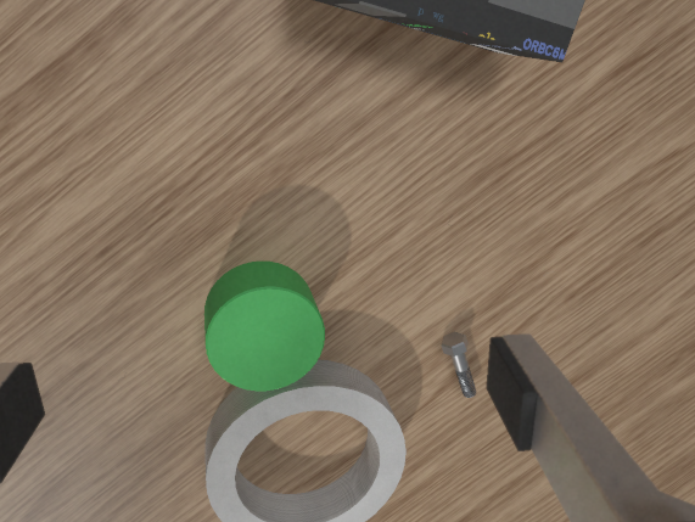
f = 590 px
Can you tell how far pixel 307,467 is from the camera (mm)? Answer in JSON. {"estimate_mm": 334}
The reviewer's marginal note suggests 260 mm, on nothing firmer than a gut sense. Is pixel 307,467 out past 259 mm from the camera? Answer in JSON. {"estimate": true}
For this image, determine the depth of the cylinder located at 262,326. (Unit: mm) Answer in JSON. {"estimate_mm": 257}
